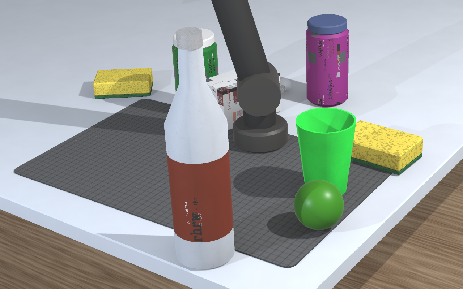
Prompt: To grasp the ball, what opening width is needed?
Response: About 6.6 centimetres

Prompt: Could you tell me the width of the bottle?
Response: About 7.4 centimetres

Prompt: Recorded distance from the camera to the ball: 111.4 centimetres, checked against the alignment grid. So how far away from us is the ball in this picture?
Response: 111.4 centimetres

